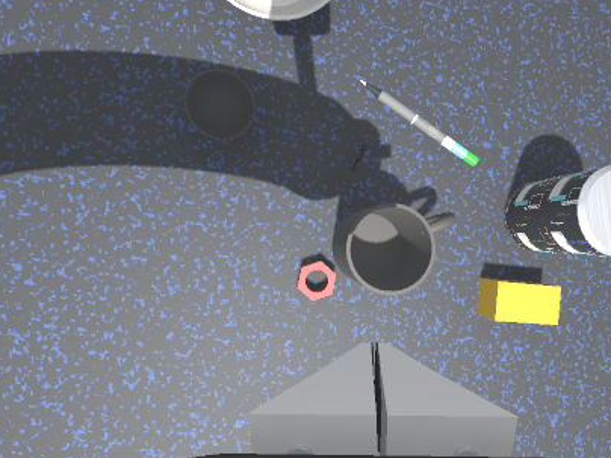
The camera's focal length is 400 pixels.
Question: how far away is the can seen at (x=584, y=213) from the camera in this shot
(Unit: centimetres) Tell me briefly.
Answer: It's roughly 28.1 centimeters from the lens.

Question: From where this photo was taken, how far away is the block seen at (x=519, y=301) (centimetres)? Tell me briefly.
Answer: 35.2 centimeters, roughly.

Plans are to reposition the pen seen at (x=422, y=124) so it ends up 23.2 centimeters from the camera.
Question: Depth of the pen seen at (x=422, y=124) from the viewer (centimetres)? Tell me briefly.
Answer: Somewhere near 37.8 centimeters.

